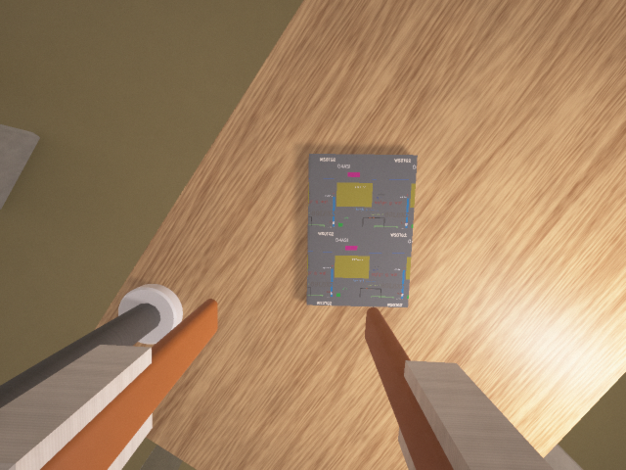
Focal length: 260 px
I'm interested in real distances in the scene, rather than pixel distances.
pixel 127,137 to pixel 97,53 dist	41 centimetres.
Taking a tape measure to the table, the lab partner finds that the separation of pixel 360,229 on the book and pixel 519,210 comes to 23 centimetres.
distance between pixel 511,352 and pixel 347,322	25 centimetres.
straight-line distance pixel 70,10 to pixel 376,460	205 centimetres.
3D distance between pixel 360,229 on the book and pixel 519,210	23 centimetres.
